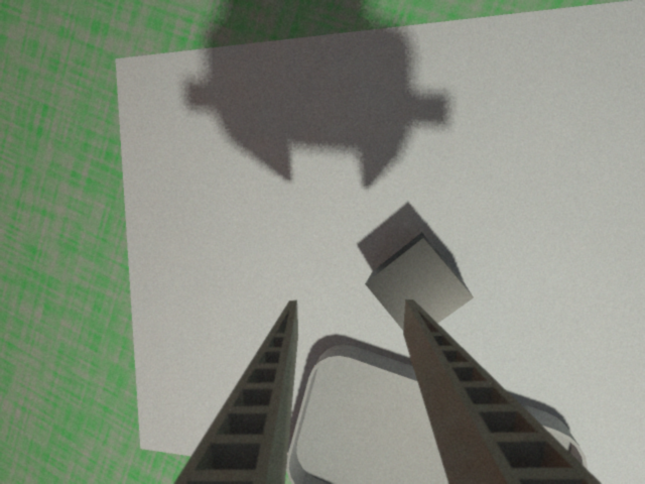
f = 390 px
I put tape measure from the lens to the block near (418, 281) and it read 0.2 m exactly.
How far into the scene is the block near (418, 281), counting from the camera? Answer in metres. Depth: 0.2 m.
